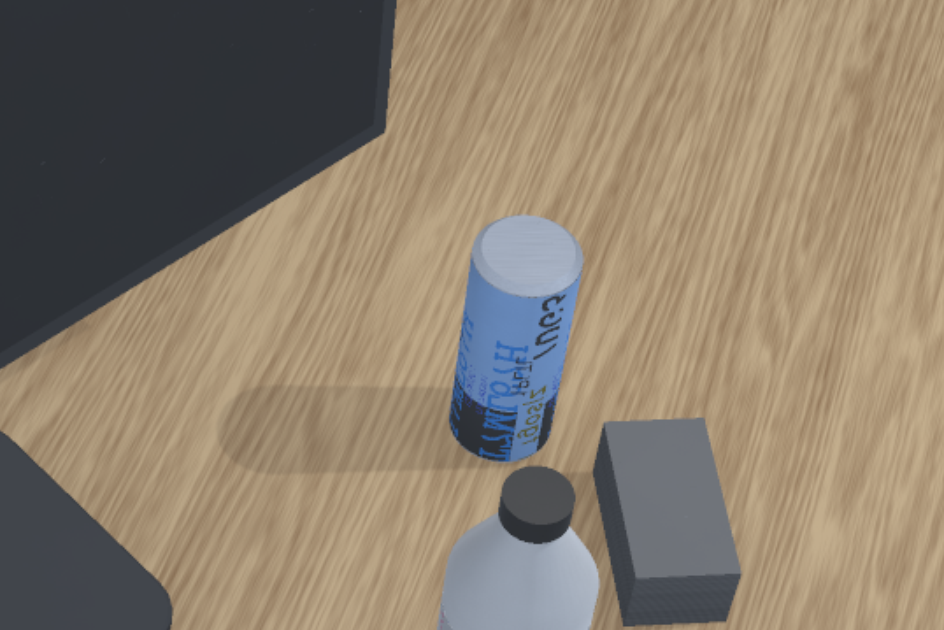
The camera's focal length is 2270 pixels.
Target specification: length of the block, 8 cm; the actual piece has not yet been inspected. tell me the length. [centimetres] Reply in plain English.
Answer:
around 10.4 cm
